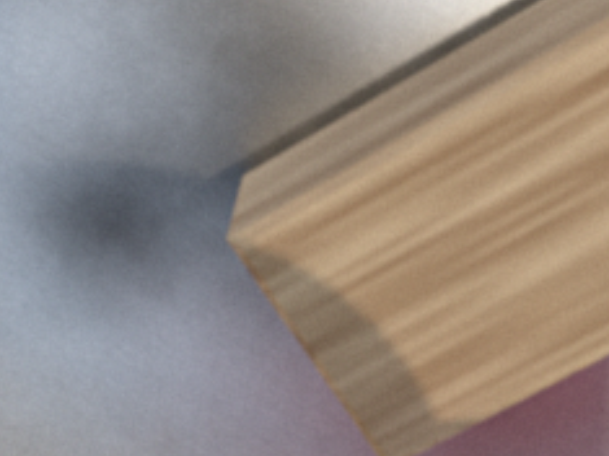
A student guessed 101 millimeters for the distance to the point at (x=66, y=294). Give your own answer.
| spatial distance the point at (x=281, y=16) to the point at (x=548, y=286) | 52 millimeters |
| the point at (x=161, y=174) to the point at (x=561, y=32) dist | 61 millimeters |
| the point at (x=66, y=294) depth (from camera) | 171 millimeters |
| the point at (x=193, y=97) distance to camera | 160 millimeters |
